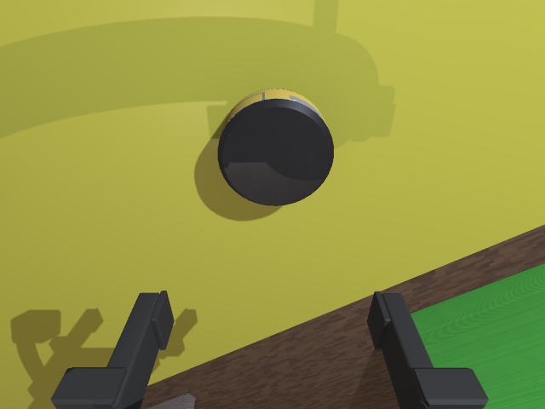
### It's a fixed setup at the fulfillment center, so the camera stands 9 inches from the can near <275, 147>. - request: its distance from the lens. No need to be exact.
9 inches

